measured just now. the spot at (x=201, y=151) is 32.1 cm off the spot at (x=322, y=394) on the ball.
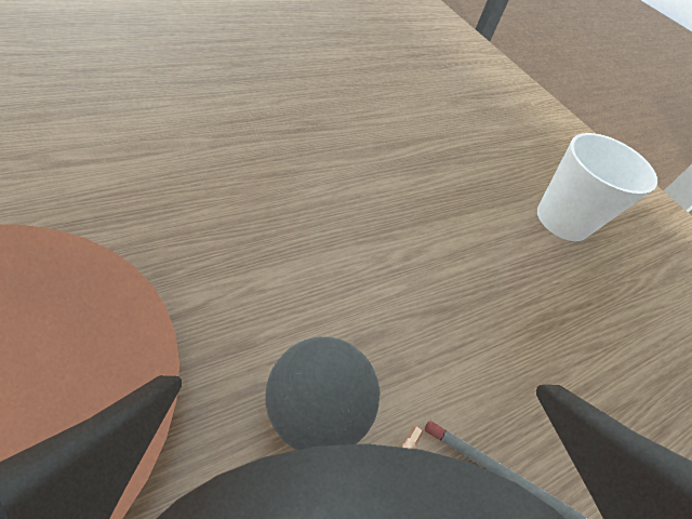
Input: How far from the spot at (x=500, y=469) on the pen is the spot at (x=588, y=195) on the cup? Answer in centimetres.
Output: In the real scene, the spot at (x=588, y=195) on the cup and the spot at (x=500, y=469) on the pen are separated by 28.6 cm, point to point.
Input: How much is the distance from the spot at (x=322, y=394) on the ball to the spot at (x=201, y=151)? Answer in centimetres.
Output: A string stretched from the spot at (x=322, y=394) on the ball to the spot at (x=201, y=151) would measure 32.1 cm.
